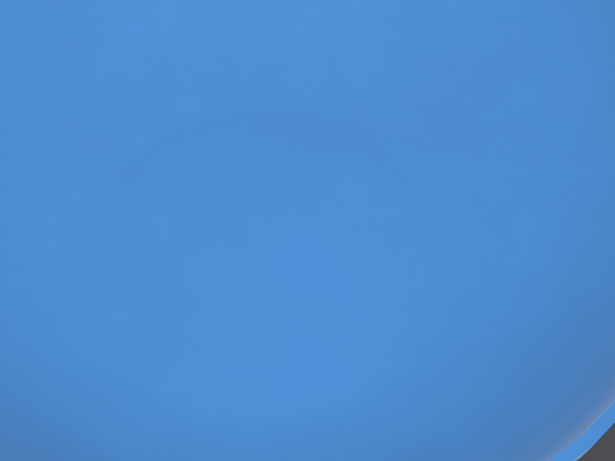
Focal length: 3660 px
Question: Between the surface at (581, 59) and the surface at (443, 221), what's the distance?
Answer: Just about 4.6 centimetres.

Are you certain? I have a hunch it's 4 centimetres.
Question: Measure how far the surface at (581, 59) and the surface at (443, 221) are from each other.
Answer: That's roughly 4.6 centimetres.

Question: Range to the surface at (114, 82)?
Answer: Roughly 81 centimetres.

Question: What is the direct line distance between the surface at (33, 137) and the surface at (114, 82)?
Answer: Somewhere around 2.3 centimetres.

